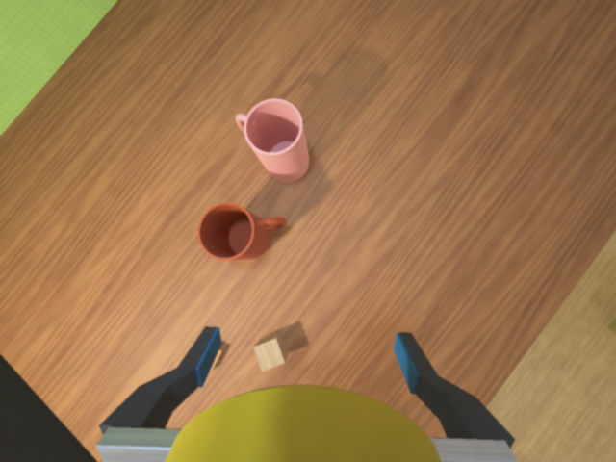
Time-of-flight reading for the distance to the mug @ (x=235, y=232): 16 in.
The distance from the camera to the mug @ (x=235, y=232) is 16 in.
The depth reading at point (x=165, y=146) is 17.3 in.
